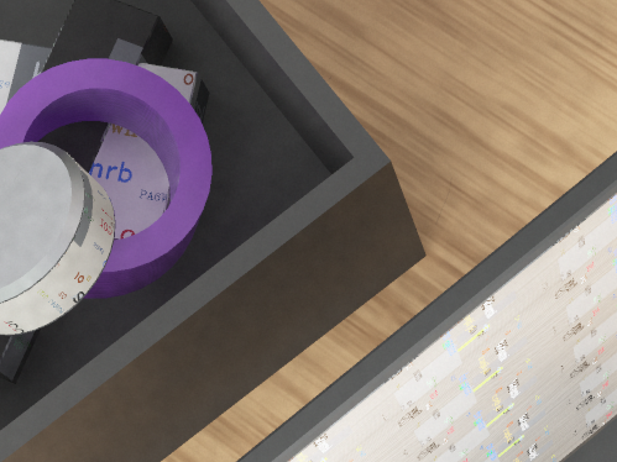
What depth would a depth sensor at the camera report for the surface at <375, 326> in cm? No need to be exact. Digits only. 128
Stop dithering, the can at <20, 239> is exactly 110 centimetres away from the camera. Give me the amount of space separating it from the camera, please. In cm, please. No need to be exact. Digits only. 110
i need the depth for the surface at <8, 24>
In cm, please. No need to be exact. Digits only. 130
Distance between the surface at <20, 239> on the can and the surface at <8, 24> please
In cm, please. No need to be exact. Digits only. 23
